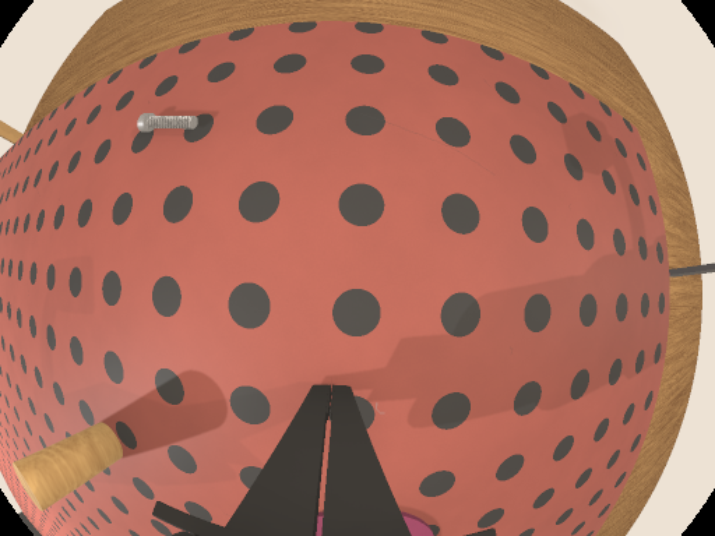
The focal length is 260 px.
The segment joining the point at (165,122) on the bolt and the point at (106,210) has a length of 7cm.
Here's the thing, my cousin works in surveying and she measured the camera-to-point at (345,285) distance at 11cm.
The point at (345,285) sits 11cm from the camera.
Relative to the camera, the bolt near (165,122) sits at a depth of 10cm.
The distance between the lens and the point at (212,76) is 12cm.
